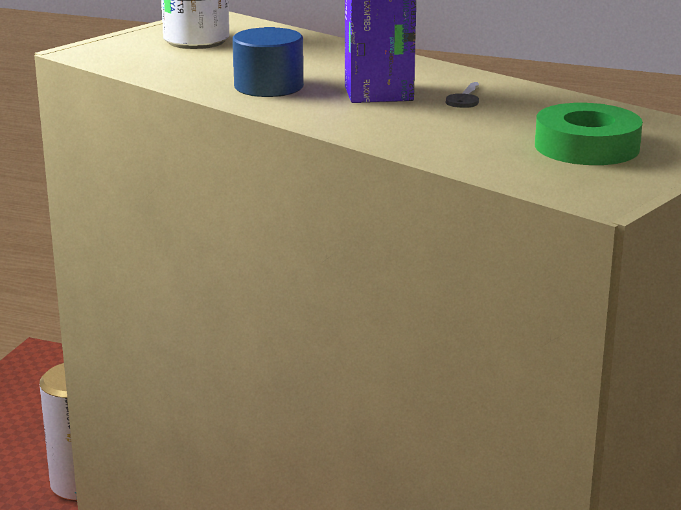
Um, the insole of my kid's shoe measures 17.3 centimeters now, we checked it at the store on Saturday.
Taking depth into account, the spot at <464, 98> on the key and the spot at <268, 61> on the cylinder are 13.9 centimeters apart.
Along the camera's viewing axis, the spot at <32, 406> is 146.3 centimeters out.
